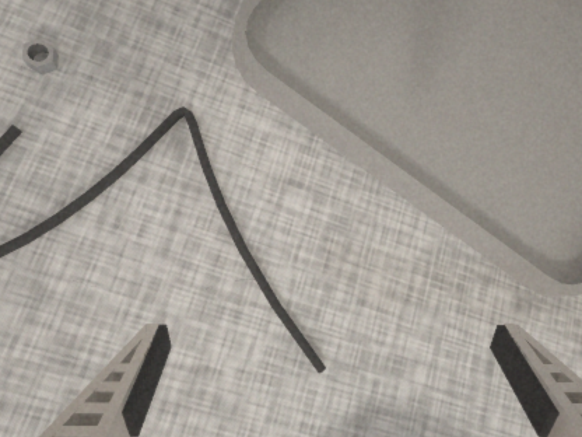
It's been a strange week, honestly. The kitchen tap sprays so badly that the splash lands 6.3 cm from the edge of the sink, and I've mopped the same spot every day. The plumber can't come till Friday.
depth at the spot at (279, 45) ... 23.2 cm.
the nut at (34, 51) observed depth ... 20.5 cm.
